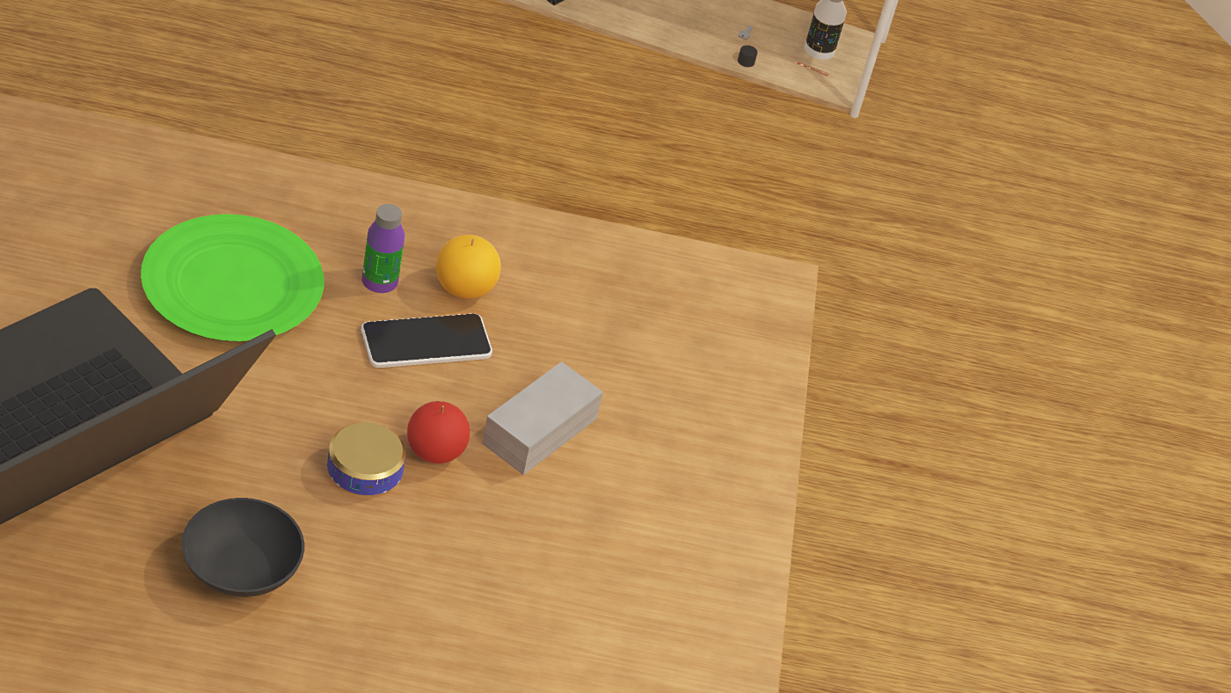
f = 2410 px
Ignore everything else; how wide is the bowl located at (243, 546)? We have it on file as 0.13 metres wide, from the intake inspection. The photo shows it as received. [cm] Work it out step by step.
Physical span ≈ 13.0 cm (given)
There's nothing to calculate: the width is 13.0 cm.
